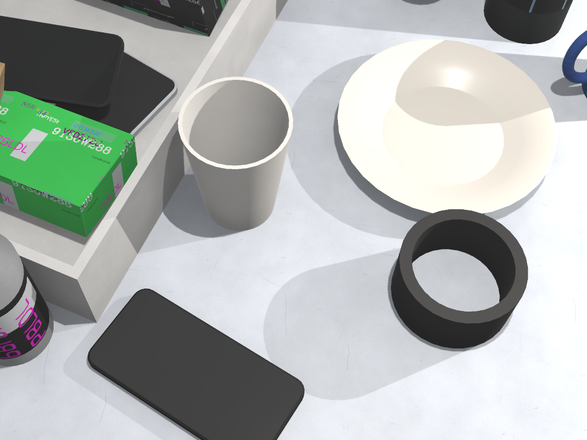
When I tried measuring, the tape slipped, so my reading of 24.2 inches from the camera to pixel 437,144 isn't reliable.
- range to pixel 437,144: 28 inches
